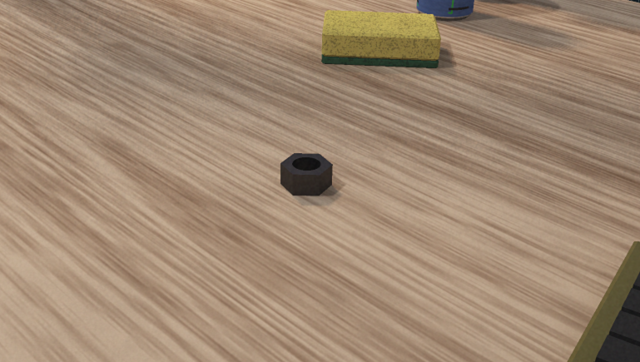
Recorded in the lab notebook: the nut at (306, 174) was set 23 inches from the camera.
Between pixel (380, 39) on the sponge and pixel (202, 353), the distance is 18.5 inches.
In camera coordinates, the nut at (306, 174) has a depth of 23 inches.
